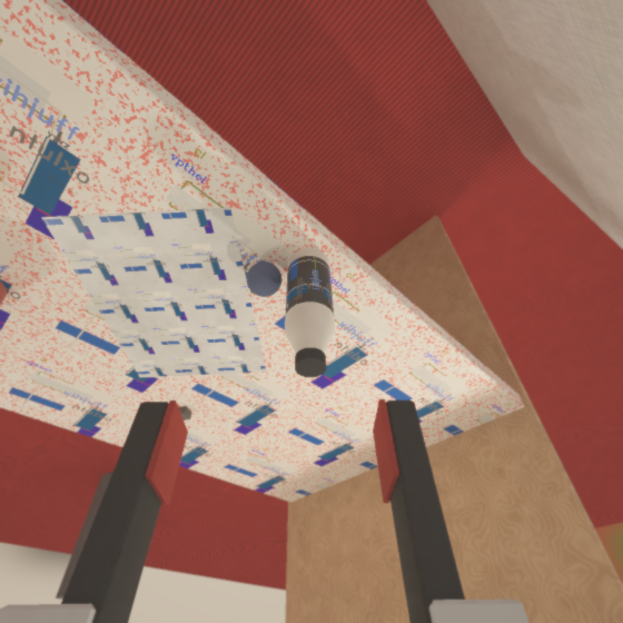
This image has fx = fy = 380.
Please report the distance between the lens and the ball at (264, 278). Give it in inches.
17 inches
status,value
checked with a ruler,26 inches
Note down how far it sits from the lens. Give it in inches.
26 inches
